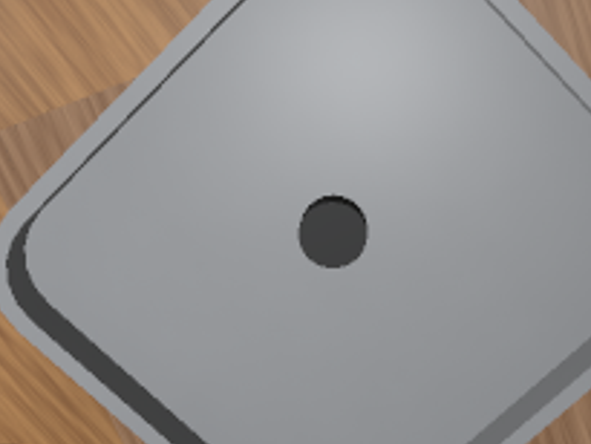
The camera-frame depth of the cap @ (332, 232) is 37.5 centimeters.
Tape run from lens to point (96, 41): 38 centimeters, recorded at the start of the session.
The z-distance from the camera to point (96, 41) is 38 centimeters.
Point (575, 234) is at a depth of 38.2 centimeters.
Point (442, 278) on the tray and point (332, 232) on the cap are 5.6 centimeters apart.
